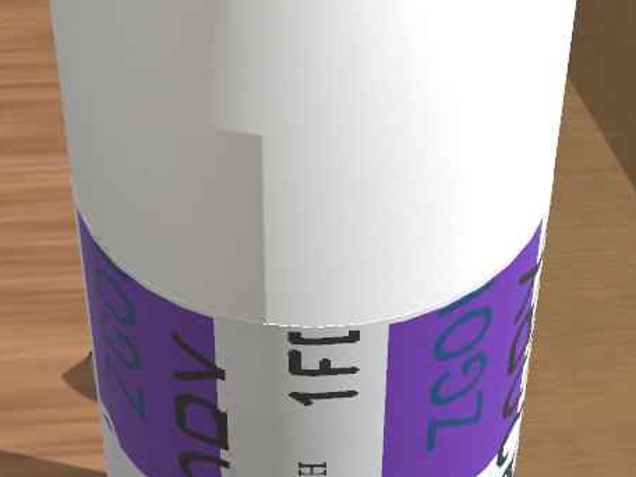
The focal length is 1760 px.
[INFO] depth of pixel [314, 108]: 22 cm.
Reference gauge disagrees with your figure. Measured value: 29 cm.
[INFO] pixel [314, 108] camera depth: 29 cm.
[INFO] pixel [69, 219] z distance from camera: 62 cm.
